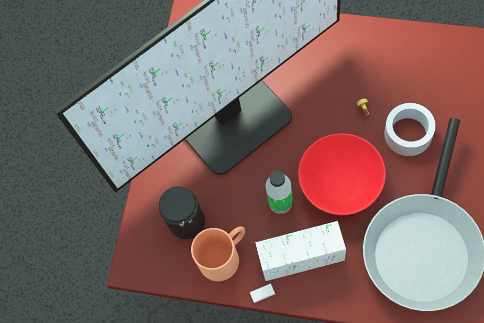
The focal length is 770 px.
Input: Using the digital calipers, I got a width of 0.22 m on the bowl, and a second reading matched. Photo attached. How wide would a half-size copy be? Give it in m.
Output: Going by the figure you gave, it's 0.11 m.
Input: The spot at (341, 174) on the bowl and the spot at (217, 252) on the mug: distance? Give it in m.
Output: It comes to 0.4 m.
